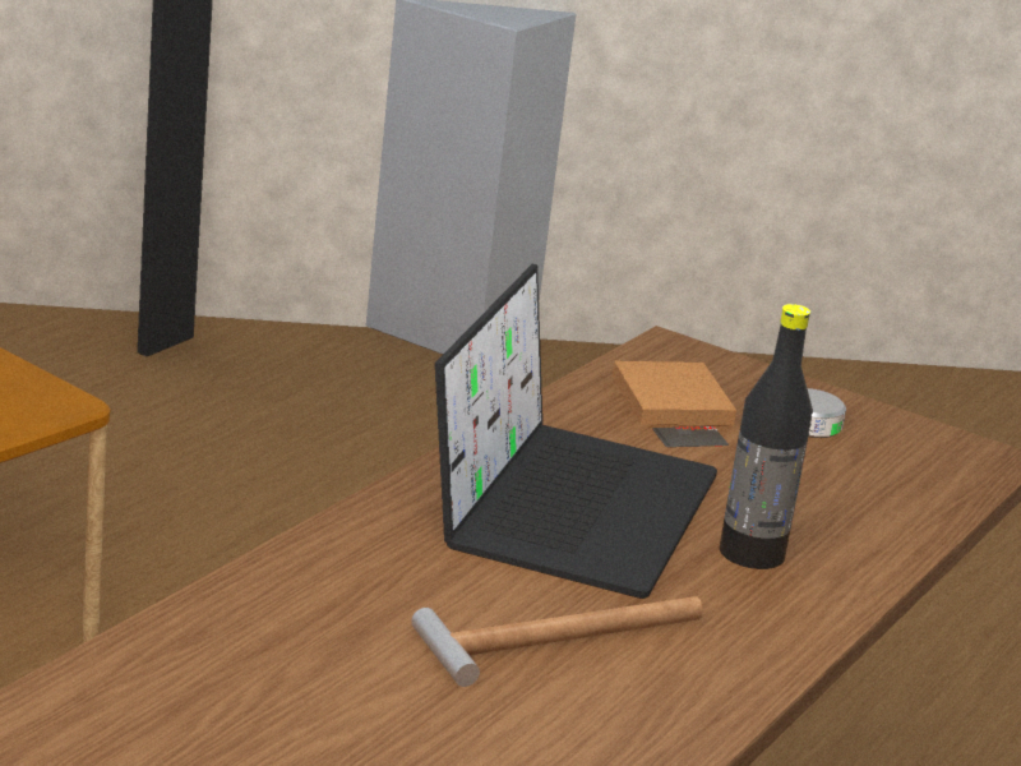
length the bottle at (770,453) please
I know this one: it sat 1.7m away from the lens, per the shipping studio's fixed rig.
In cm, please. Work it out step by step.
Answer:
Distance from the camera = 170.0 cm, as given
Opposite edges: (750, 566), (796, 305)
Size in pixels = √((796 − 750)² + (566 − 305)²) = 265 px
Focal length ≈ 2100 px
Actual size = distance from the camera × size in pixels ÷ focal length = 170.0 × 265 ÷ 2100 = 21.5 cm
